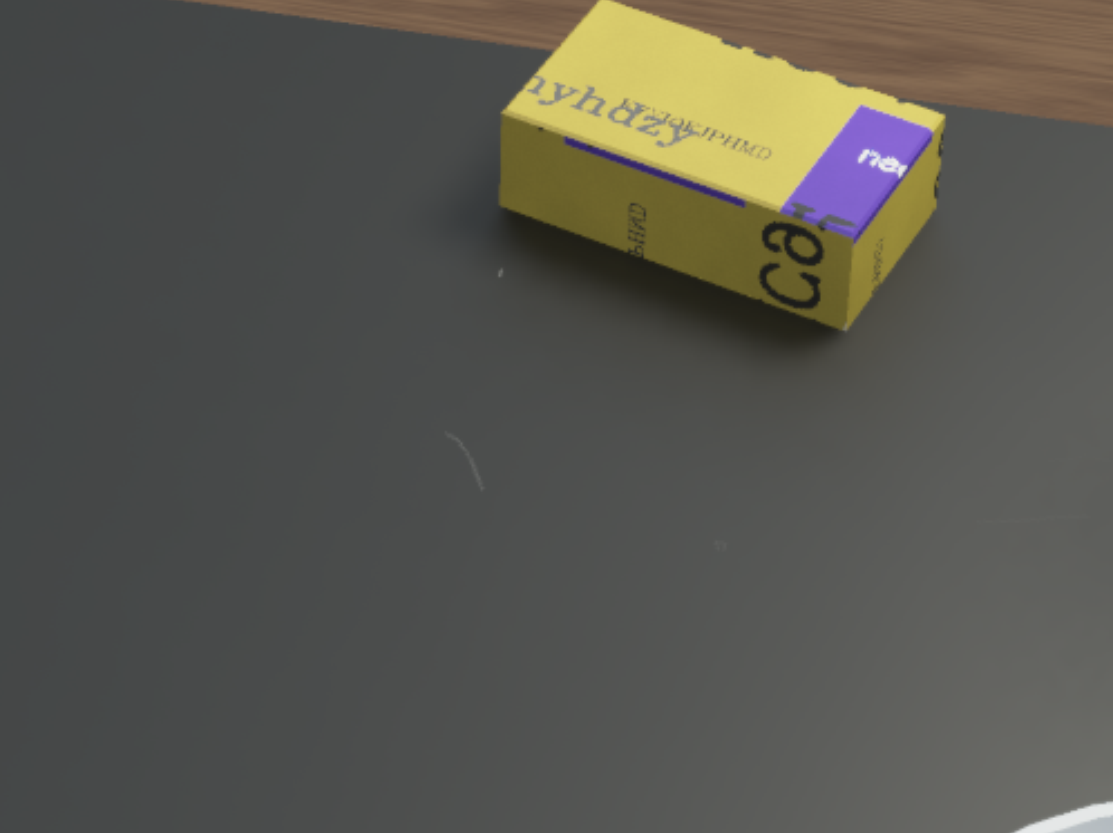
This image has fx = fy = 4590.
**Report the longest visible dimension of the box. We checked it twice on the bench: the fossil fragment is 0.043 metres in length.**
0.09 metres

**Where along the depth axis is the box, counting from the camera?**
0.963 metres

